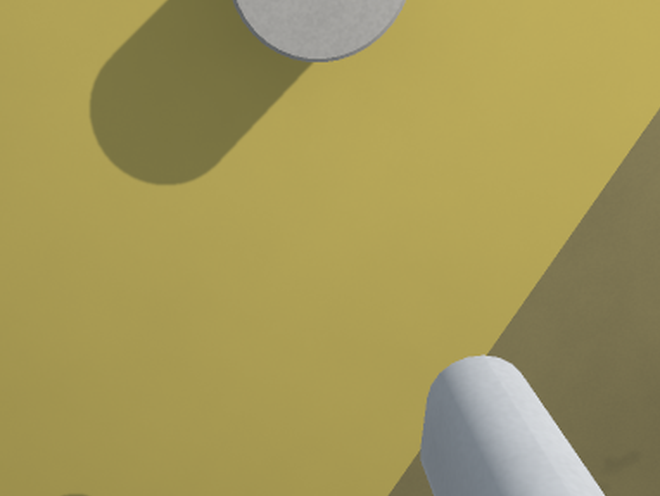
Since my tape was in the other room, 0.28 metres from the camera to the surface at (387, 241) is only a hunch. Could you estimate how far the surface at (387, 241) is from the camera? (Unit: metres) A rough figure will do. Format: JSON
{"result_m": 0.2}
